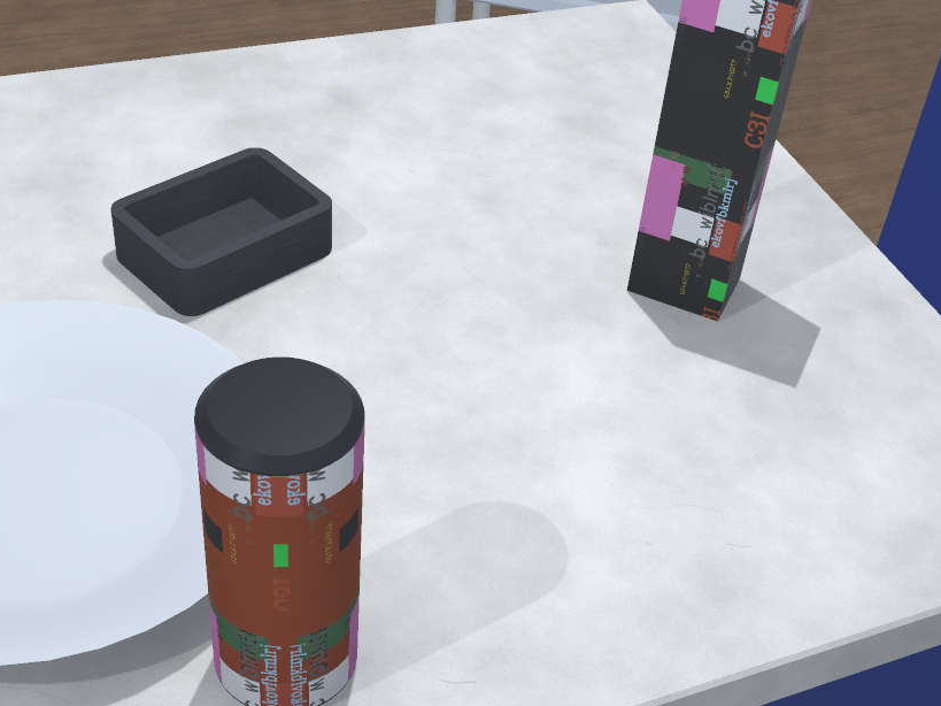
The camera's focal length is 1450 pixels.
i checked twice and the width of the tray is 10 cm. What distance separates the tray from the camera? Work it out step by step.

Real size ≈ 10.0 cm, as given
Edges: (127, 269), (322, 192)
Size in pixels = √((322 − 127)² + (269 − 192)²) = 210 px
Depth = focal length × real size / size in pixels = 1450 × 10.0 / 210 = 69.0 cm
